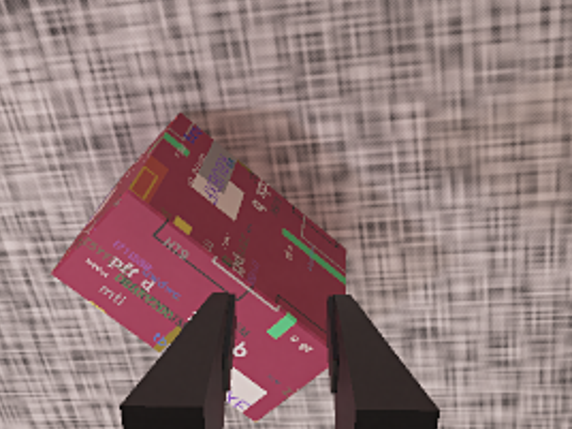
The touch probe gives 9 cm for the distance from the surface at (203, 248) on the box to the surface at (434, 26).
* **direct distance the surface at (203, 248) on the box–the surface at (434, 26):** 9 cm.
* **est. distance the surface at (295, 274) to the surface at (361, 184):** 4 cm.
